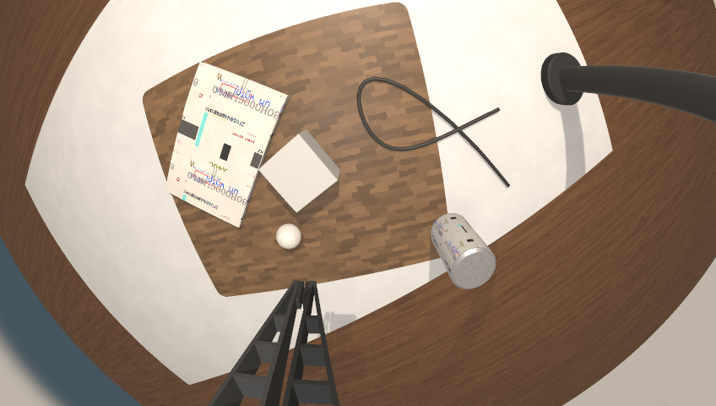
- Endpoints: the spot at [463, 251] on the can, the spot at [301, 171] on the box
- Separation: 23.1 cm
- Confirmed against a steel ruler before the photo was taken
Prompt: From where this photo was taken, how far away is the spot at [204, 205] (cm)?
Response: The spot at [204, 205] sits 42.1 cm from the camera.

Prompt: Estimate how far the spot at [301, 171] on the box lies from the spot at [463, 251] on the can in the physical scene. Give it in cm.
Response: The distance from the spot at [463, 251] on the can to the spot at [301, 171] on the box is 23.1 cm.

